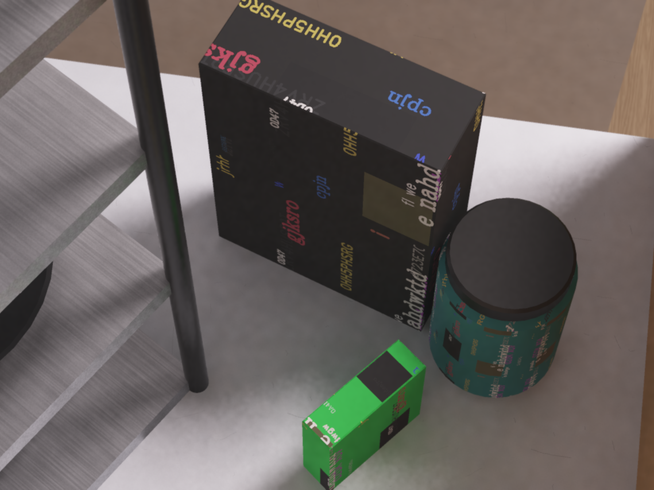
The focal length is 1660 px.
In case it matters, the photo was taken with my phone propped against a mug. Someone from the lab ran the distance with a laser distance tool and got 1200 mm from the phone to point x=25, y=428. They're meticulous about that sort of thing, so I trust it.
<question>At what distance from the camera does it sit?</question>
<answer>1200 mm.</answer>
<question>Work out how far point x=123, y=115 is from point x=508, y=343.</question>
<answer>463 mm.</answer>
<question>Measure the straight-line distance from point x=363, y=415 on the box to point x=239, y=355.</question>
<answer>179 mm.</answer>
